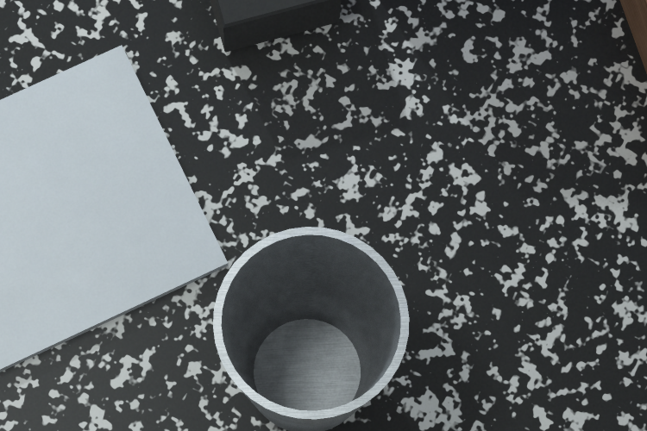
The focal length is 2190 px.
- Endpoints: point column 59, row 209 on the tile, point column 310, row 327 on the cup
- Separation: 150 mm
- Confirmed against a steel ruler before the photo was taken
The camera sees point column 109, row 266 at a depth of 1175 mm.
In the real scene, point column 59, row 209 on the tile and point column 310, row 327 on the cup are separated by 150 mm, point to point.
